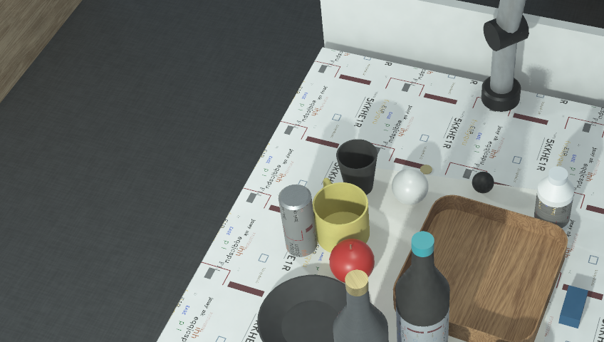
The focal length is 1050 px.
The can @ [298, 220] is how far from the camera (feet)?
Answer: About 5.5 feet.
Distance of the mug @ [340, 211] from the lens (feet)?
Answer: About 5.9 feet.
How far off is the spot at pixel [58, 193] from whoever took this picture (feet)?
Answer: About 9.1 feet.
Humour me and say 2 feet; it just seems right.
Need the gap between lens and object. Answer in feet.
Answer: About 9.1 feet.
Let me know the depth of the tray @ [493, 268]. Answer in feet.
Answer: About 5.6 feet.
